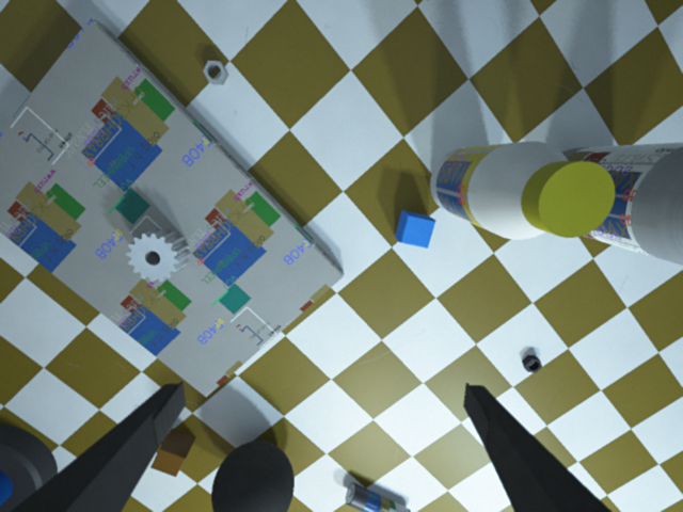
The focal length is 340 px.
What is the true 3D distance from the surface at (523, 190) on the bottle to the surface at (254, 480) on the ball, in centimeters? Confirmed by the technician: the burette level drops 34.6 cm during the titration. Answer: ~27 centimeters
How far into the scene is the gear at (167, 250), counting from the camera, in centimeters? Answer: ~22.3 centimeters
